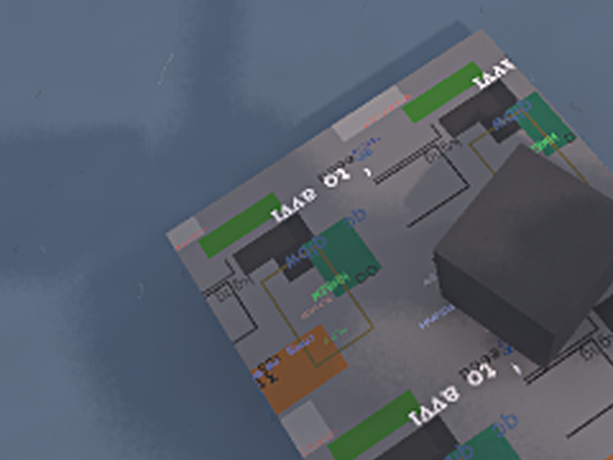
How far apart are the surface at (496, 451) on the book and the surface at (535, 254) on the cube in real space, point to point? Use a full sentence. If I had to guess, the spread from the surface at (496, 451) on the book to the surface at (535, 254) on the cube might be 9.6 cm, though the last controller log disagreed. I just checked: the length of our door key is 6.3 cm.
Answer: Taking depth into account, the surface at (496, 451) on the book and the surface at (535, 254) on the cube are 5.4 cm apart.
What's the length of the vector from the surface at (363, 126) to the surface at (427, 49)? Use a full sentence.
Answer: Measured point to point, the surface at (363, 126) and the surface at (427, 49) are 5.6 cm apart.
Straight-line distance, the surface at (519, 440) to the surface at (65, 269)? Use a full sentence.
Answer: Going straight from the surface at (519, 440) to the surface at (65, 269) covers 16.4 cm.
